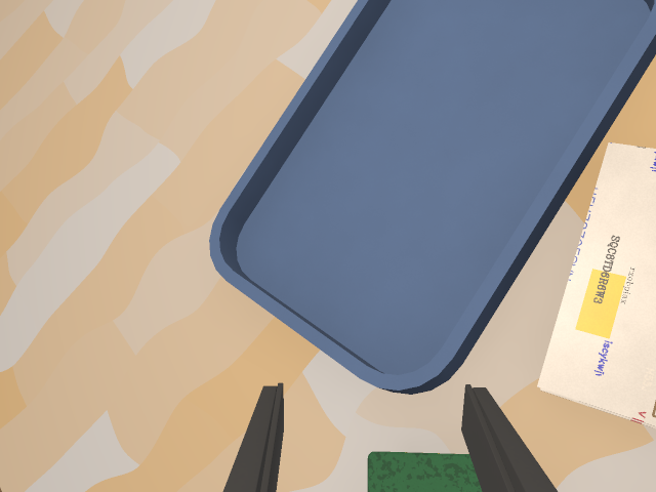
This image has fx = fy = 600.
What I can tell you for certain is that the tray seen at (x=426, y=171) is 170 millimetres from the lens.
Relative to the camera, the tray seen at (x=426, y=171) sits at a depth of 170 millimetres.
